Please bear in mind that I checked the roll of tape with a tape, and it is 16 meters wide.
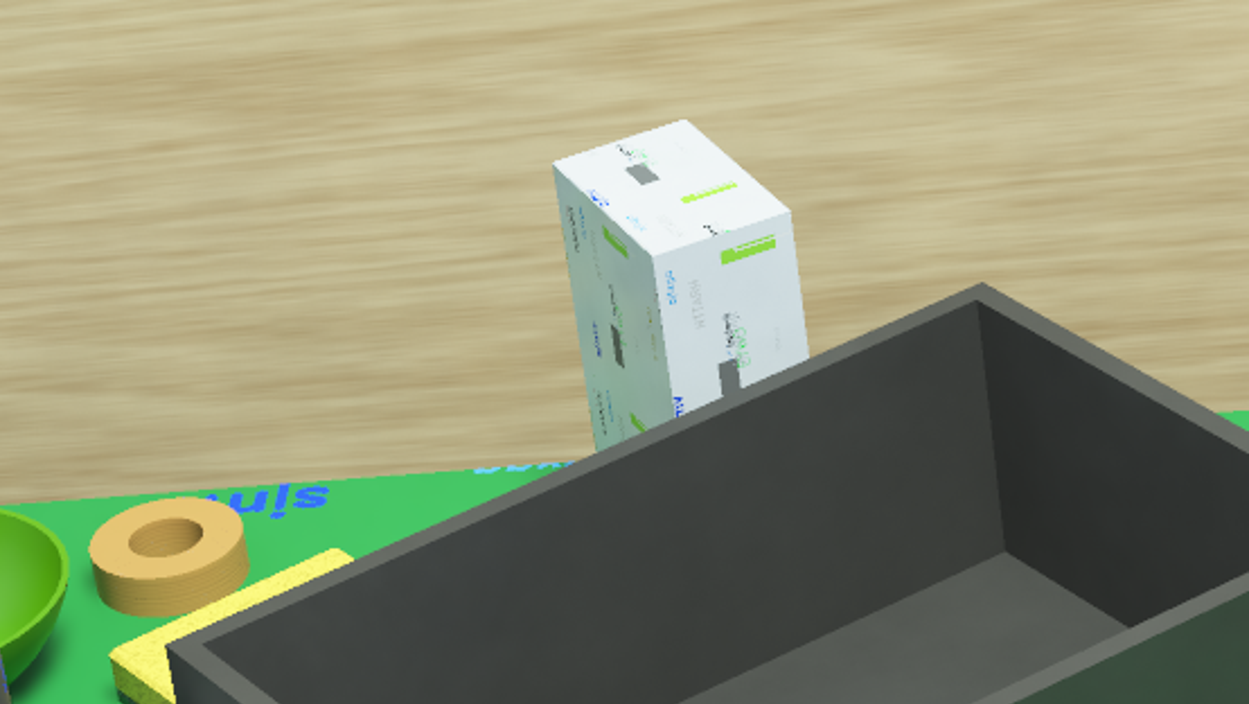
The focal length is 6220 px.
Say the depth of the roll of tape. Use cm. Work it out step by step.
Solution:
16 meters can't be right, so I'll go by the picture.
Actual span ≈ 6.4 cm
Edge pixels: (93, 572), (244, 542)
Apparent span = sqrt((244 - 93)^2 + (572 - 542)^2) = 154 px
Distance = focal length * actual span / apparent span = 6220 * 6.4 / 154 = 258.5 cm
